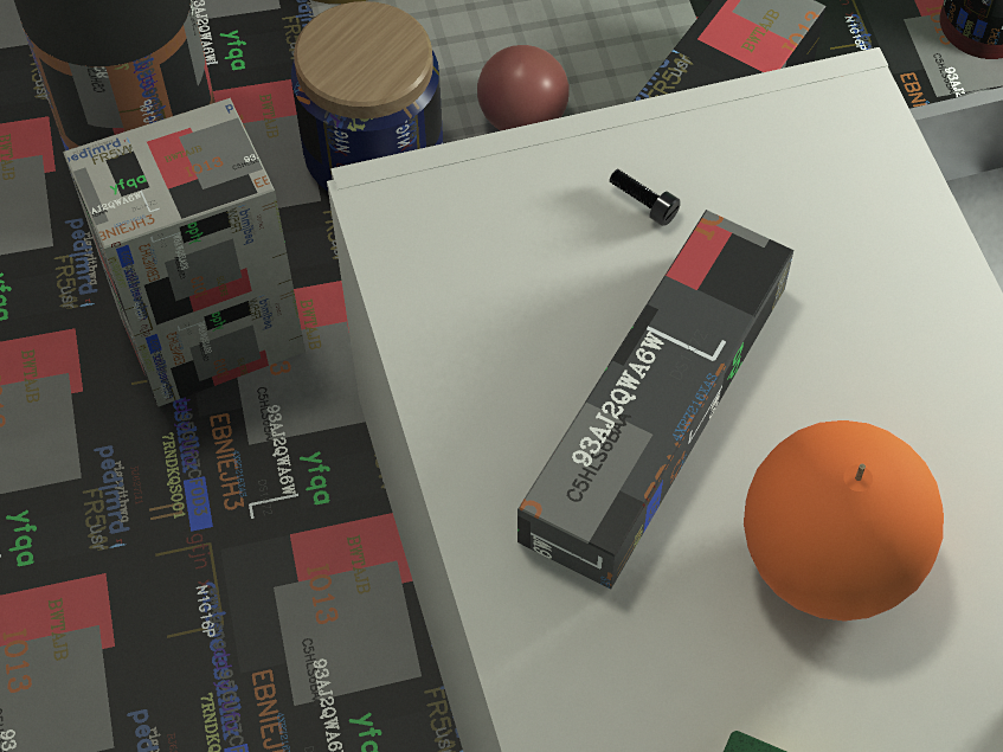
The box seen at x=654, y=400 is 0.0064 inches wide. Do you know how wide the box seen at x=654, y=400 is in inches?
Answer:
I think there's been a mix-up: it looks like 1.9 inches, not 0.0064 inches.
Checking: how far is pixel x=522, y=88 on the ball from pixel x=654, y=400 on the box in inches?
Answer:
approximately 15 inches
